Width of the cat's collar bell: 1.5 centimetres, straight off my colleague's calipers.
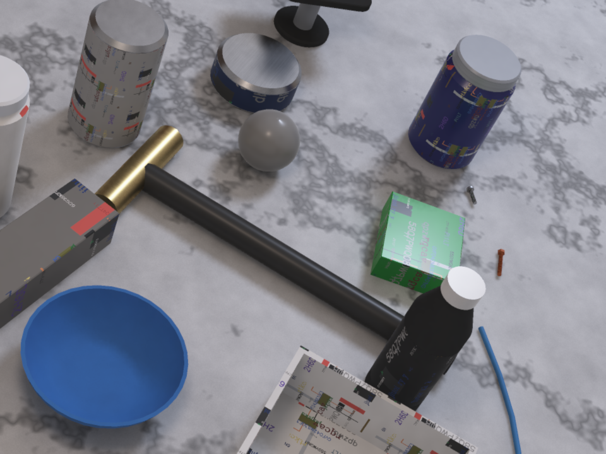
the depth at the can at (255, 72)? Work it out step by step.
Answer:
Real size ≈ 8.3 cm
Edges: (215, 59), (297, 88)
Size in the image = √((297 - 215)² + (88 - 59)²) = 87 px
Focal length ≈ 1140 px
Depth = focal length · real size / size in the image = 1140 · 8.3 / 87 = 108.8 cm
